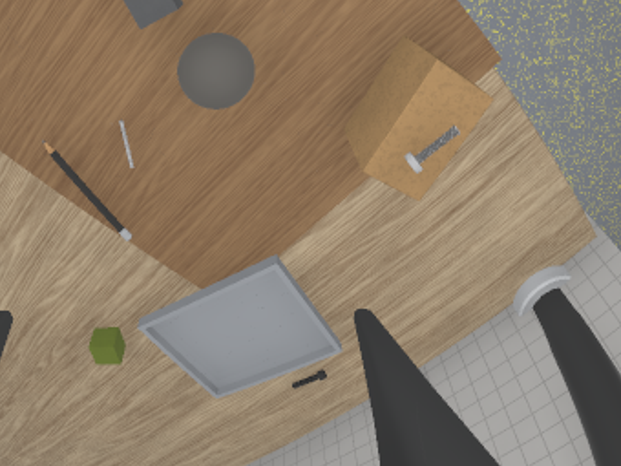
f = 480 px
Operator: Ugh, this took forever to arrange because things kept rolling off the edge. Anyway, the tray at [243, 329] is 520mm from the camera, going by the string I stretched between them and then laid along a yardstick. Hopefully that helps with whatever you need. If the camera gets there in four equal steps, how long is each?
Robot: 130mm
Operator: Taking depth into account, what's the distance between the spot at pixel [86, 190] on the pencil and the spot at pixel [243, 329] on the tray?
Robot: 231mm
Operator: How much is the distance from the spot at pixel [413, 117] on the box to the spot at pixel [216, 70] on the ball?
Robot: 137mm
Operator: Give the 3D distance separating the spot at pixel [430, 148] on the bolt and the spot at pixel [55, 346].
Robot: 489mm
